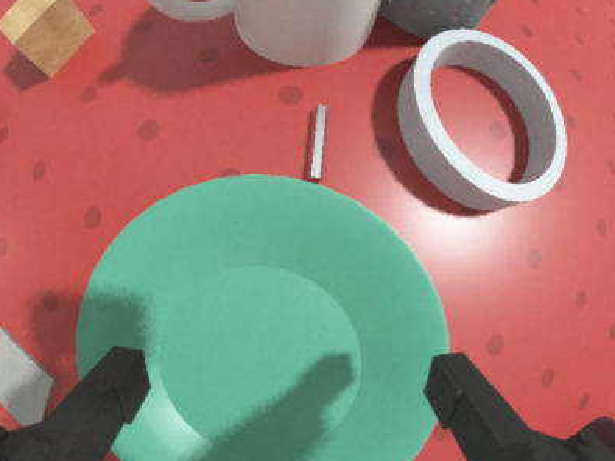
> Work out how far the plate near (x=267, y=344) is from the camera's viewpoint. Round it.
0.13 m
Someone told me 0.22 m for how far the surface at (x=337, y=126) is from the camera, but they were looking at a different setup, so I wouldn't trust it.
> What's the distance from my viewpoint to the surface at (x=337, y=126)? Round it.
0.15 m
